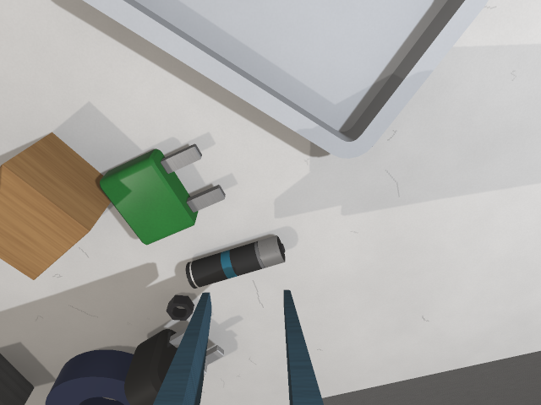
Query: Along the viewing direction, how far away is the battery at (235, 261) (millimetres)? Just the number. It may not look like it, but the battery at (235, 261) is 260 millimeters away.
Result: 260
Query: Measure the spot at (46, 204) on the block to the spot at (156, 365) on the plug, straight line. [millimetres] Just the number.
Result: 146
